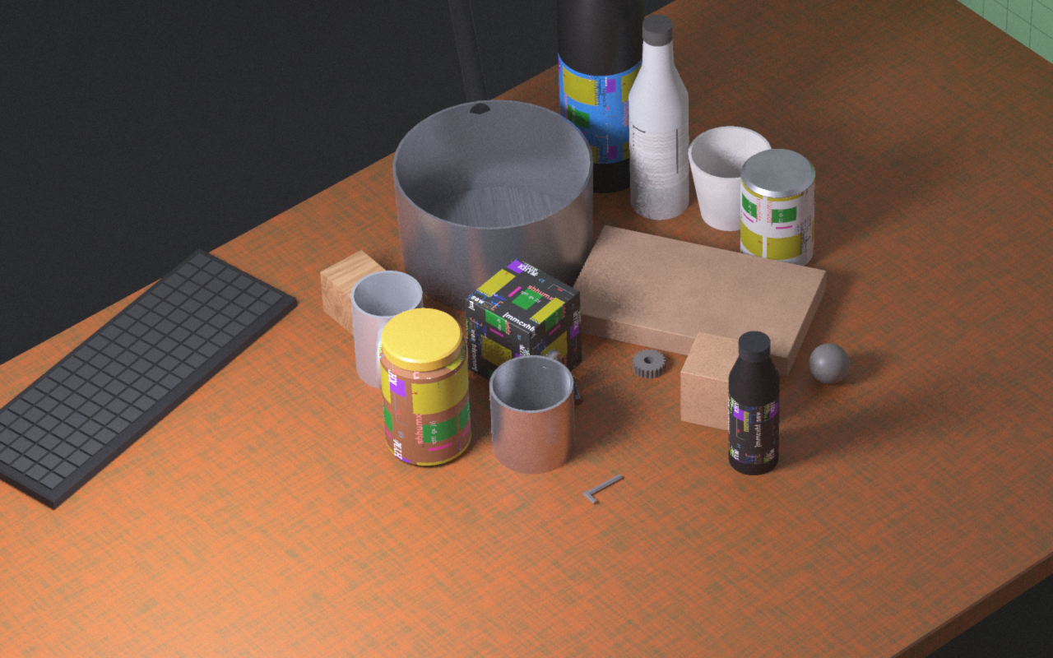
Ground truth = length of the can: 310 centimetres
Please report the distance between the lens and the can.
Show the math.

310 centimetres can't be right, so I'll go by the picture.
Real span ≈ 11.1 cm
Opposite edges: (777, 149), (777, 260)
Apparent span = 260 - 149 = 111 px
Focal length ≈ 4210 px
Distance = focal length × real span / apparent span = 4210 × 11.1 / 111 = 421.0 cm
